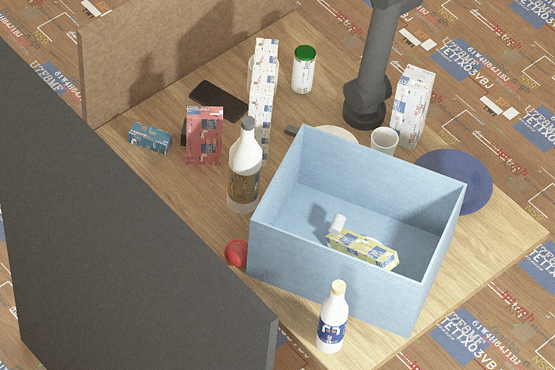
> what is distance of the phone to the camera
about 3.66 m
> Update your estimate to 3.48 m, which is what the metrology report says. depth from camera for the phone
3.48 m
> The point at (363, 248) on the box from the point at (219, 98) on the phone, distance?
about 0.58 m
